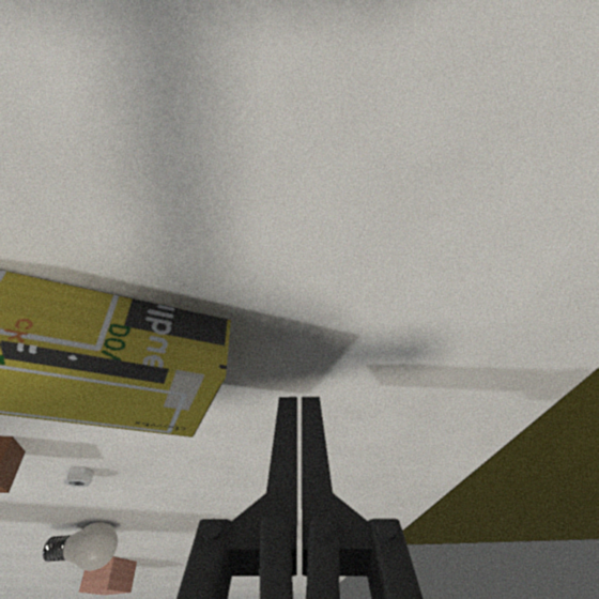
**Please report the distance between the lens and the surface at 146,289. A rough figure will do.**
Somewhere near 12 cm.

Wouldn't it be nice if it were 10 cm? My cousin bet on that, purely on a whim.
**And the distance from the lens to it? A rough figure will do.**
Estimated at 12 cm.

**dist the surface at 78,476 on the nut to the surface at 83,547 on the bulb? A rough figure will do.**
Straight line: 11 cm.

